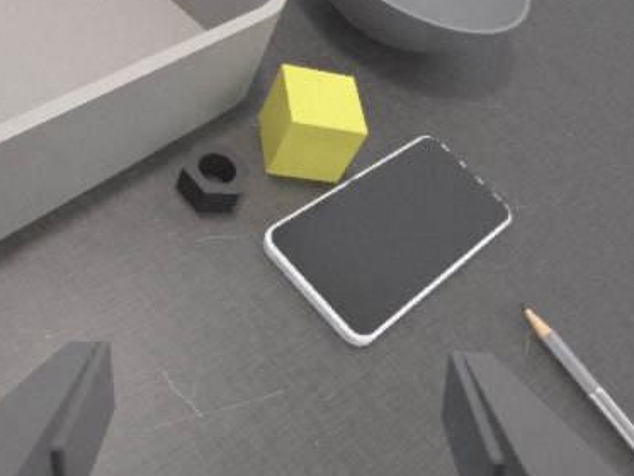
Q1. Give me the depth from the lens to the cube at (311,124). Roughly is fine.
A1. 37 centimetres

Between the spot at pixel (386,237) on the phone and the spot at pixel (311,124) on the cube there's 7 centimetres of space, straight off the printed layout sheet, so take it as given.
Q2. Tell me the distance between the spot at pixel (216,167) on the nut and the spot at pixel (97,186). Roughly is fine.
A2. 6 centimetres

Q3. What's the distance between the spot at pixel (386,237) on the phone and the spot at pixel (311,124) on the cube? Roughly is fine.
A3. 7 centimetres

